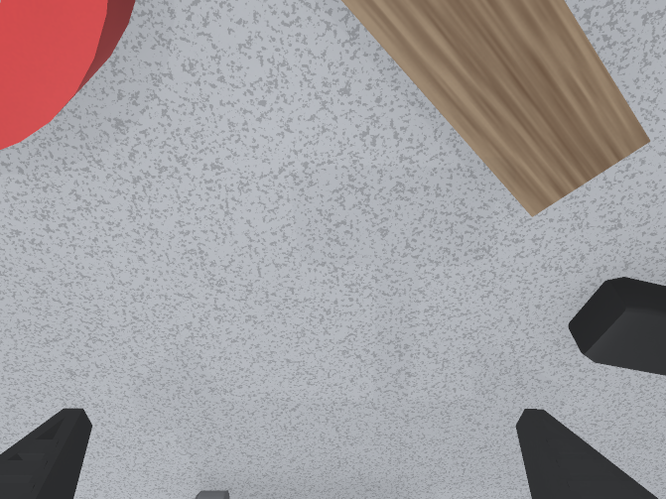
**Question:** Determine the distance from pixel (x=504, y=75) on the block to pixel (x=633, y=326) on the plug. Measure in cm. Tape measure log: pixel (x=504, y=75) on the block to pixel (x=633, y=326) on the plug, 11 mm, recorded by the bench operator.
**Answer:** I think there's been a mix-up: it looks like 10.6 centimetres, not 11 mm.

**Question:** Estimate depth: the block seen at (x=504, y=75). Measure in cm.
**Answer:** 11.3 centimetres

